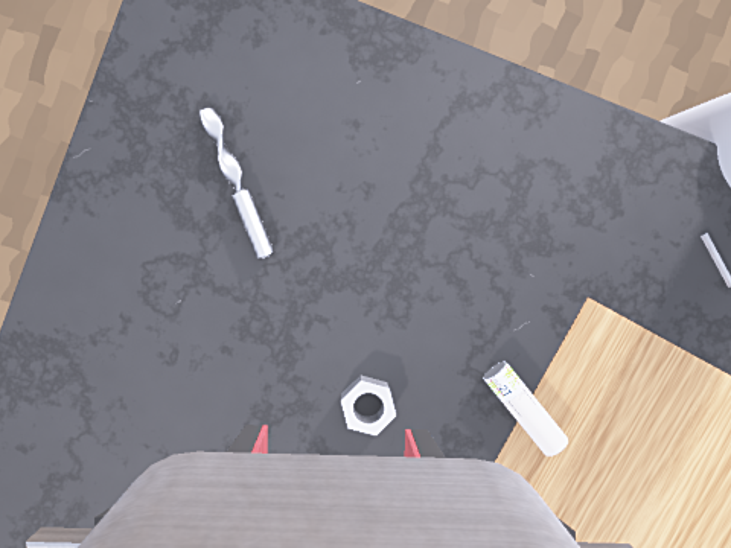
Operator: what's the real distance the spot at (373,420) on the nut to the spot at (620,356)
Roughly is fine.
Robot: 17 cm
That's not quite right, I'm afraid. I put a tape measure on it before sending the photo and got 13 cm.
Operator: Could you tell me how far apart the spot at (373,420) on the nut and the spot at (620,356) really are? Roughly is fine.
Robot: 13 cm
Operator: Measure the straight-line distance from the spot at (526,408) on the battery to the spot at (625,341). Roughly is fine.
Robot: 6 cm
